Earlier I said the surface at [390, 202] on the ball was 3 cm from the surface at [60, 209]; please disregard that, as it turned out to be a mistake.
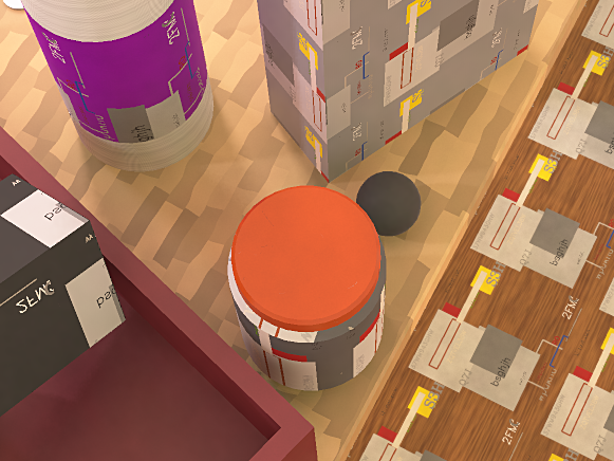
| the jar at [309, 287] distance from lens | 64.9 cm. |
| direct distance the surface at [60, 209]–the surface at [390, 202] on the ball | 19.4 cm. |
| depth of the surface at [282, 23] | 68.1 cm. |
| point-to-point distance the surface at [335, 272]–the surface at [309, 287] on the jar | 1.5 cm. |
